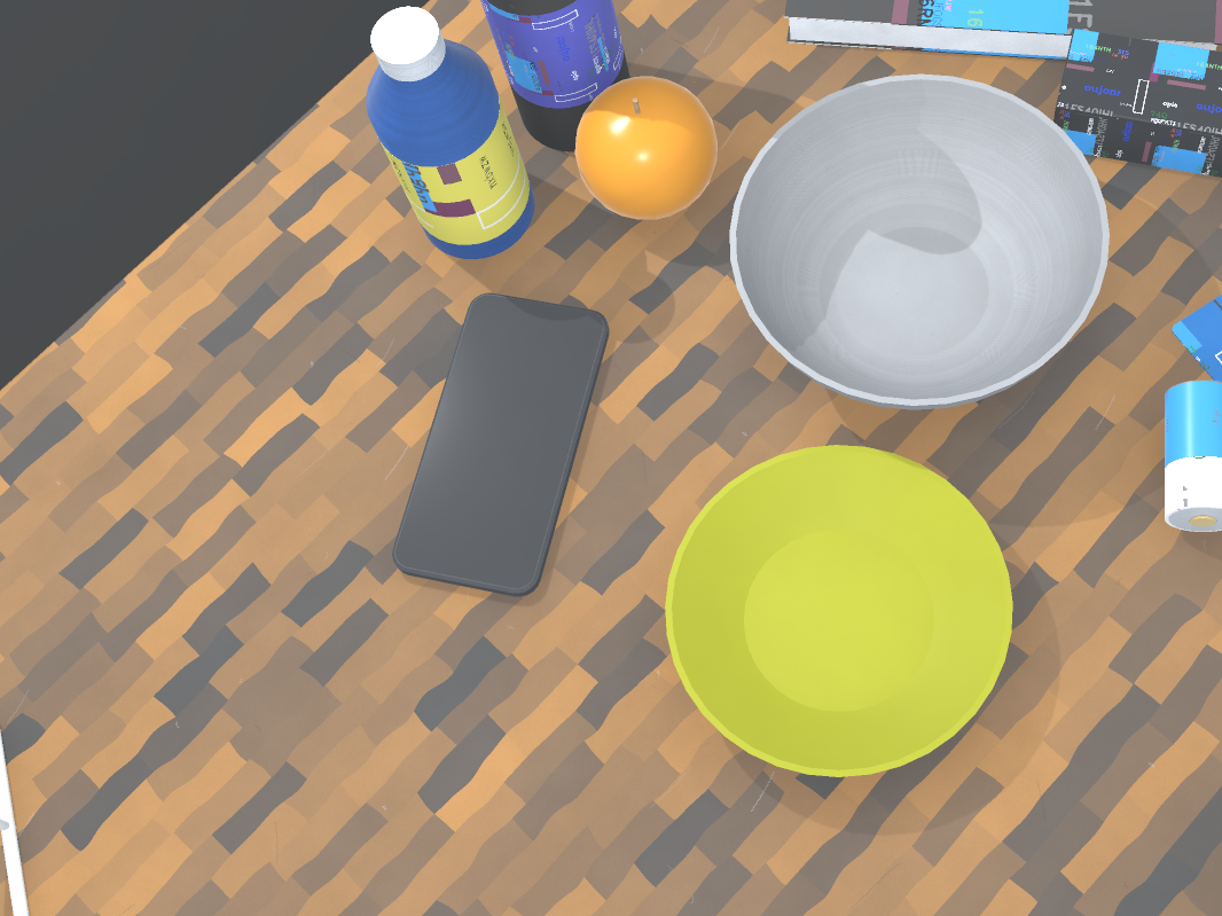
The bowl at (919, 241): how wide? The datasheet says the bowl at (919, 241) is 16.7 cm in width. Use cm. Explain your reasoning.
Real size = 16.7 cm (given)
So the width is 16.7 cm.
